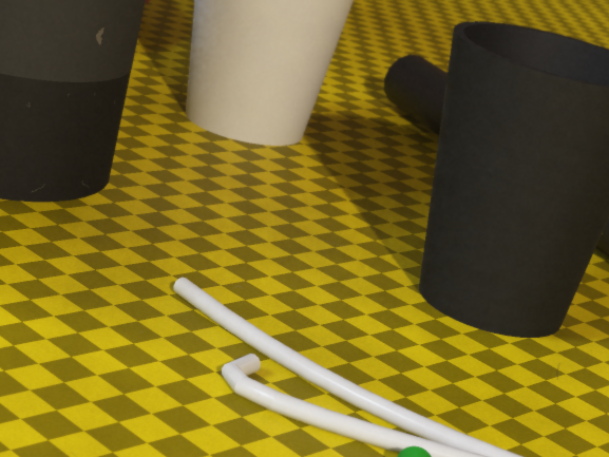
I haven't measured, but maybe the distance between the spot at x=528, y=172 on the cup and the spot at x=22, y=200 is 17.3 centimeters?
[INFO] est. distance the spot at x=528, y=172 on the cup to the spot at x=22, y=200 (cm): 15.7
